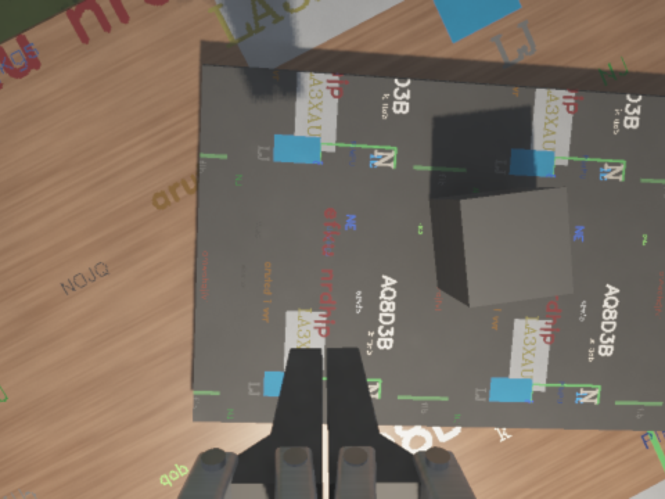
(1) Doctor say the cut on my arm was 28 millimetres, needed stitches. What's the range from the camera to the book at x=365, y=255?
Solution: The camera is 245 millimetres from the book at x=365, y=255.
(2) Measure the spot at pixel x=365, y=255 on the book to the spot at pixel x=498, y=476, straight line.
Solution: Roughly 146 millimetres.
